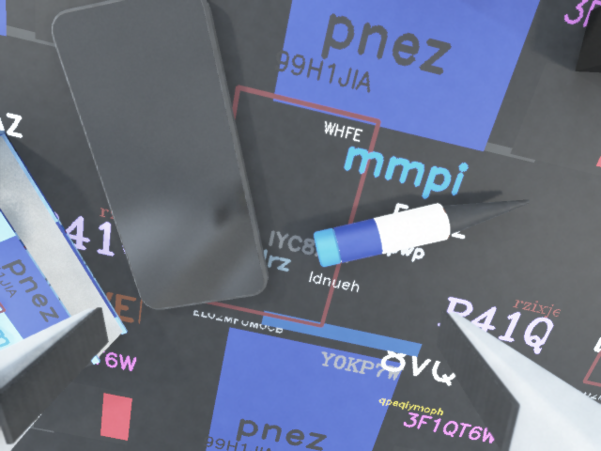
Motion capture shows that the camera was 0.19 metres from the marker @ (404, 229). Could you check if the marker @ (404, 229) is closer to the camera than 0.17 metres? nope
